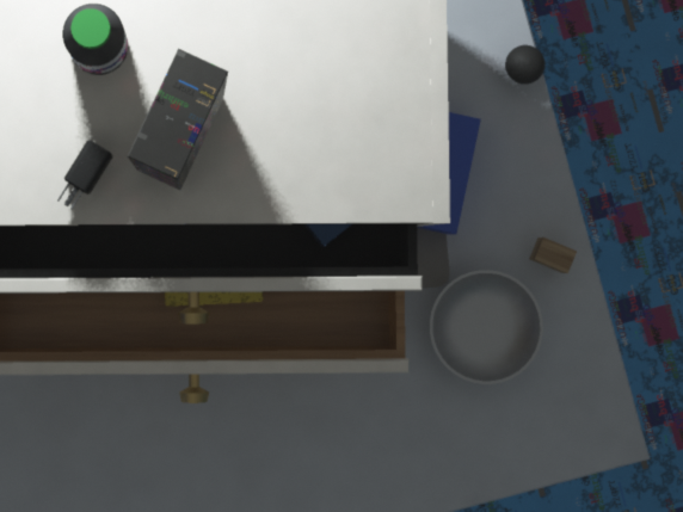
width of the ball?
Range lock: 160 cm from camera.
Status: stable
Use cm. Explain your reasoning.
Depth = 160.0 cm, as given
Edge pixels: (505, 65), (545, 65)
Size in pixels = 545 − 505 = 40 px
Focal length ≈ 1560 px
True size = depth × size in pixels / focal length = 160.0 × 40 / 1560 = 4.1 cm
